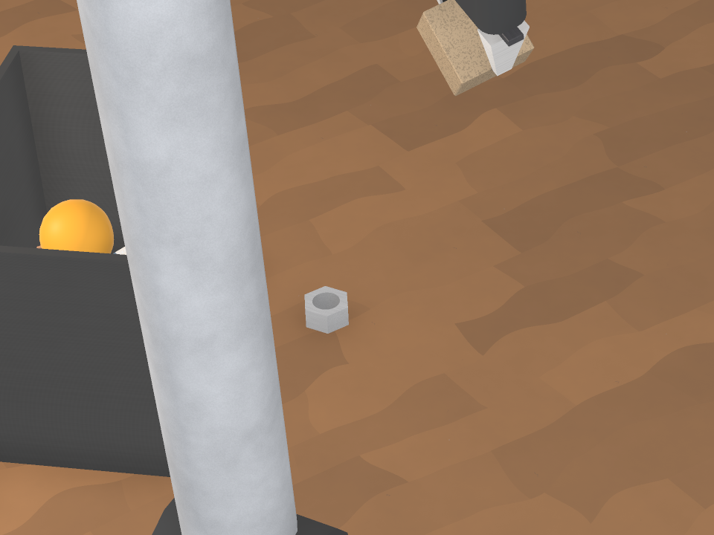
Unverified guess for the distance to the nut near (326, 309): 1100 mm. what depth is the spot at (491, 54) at about 1204 mm
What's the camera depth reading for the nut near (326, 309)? about 1567 mm
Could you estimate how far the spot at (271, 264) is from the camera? about 1625 mm
